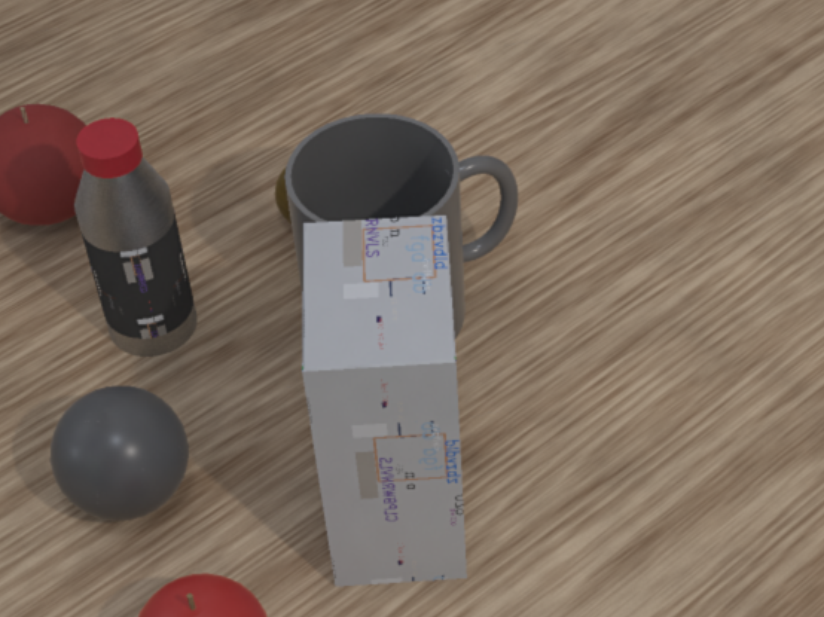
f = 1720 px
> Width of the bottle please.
Approx. 46 millimetres.
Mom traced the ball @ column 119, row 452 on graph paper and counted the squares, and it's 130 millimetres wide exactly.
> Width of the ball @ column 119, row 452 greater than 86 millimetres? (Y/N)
Y.
